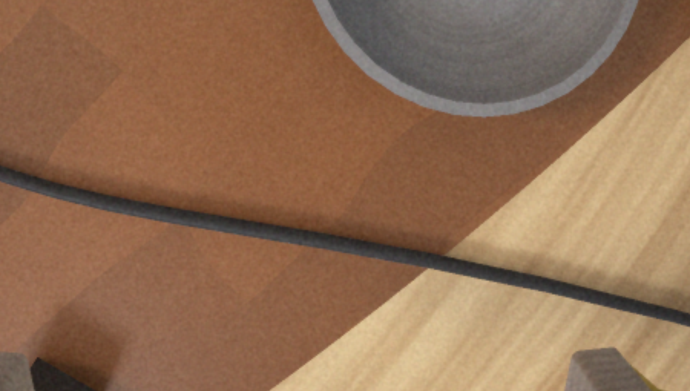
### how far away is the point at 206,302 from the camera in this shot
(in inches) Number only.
6.9

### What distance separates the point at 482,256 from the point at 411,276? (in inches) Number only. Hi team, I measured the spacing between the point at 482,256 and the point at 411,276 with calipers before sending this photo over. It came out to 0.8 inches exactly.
0.8

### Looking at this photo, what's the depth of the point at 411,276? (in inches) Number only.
7

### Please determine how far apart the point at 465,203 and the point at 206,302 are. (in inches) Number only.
2.9

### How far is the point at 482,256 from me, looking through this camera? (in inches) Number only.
7

